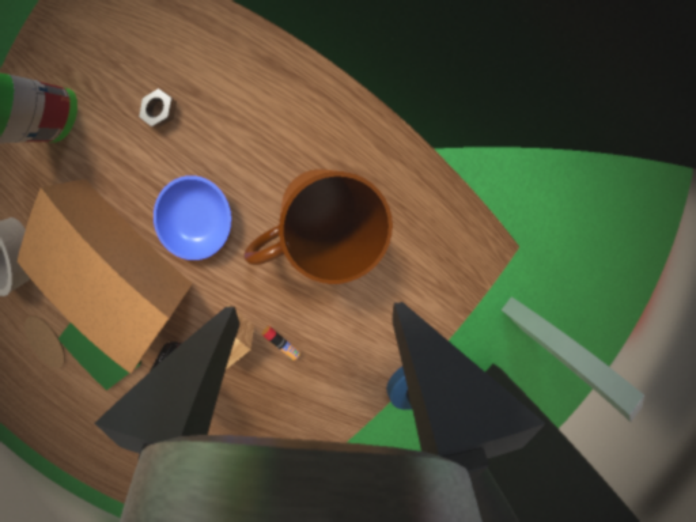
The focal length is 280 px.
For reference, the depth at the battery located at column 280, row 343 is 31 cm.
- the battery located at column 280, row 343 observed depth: 31 cm
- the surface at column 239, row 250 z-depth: 28 cm
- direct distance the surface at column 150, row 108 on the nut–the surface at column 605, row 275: 290.7 cm
